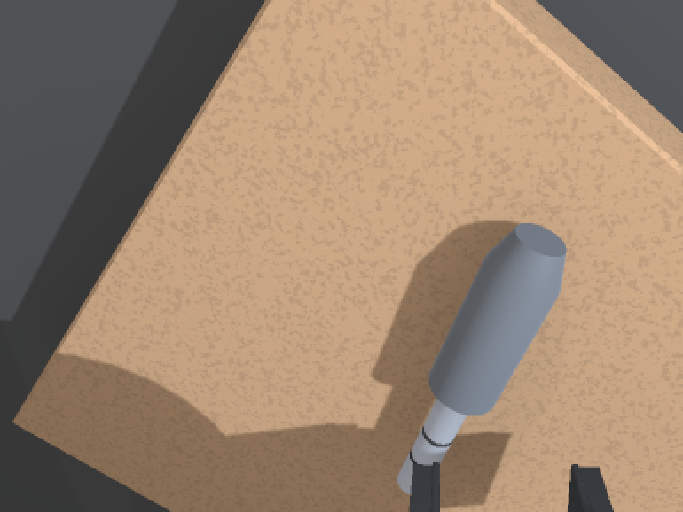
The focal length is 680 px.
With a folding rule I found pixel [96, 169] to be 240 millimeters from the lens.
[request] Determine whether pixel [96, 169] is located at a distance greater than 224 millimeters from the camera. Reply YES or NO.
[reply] YES
